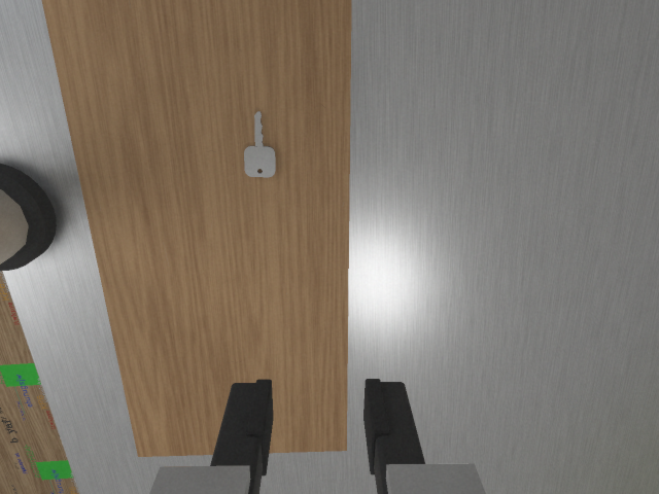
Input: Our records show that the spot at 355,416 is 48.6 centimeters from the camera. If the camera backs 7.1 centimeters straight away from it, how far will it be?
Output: 55.7 centimeters.
